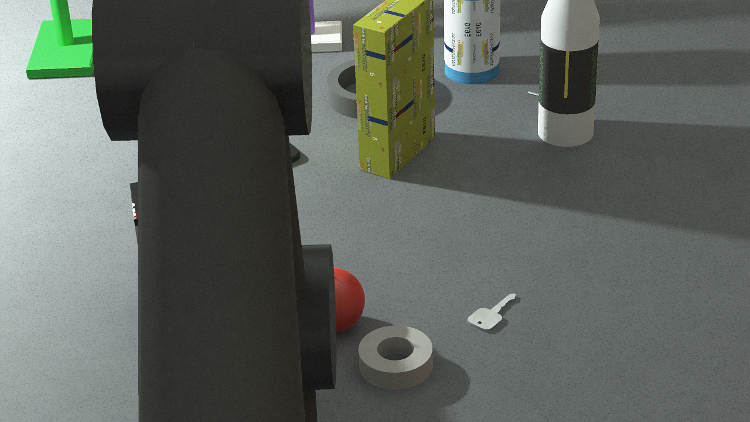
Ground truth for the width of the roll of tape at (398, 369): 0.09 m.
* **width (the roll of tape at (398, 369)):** 0.09 m
